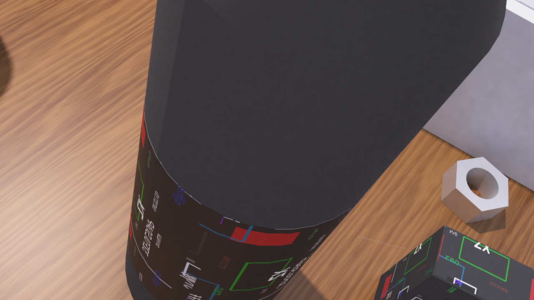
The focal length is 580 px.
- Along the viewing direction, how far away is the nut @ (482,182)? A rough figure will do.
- approx. 41 cm
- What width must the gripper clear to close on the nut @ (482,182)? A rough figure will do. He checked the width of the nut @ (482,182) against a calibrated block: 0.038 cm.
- That 0.038 cm doesn't fit this picture. I'd estimate 4 cm.
